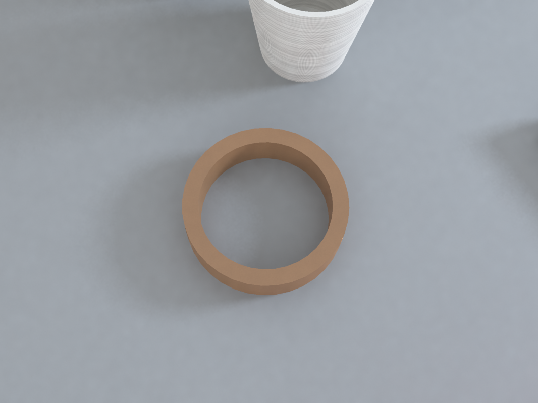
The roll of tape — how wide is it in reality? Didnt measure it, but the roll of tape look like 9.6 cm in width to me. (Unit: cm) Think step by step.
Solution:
Distance ~ 40.8 cm
Opposite edges: (182, 211), (348, 211)
Apparent size = 348 - 182 = 166 px
Focal length ~ 730 px
True size = distance * apparent size / focal length = 40.8 * 166 / 730 = 9.3 cm
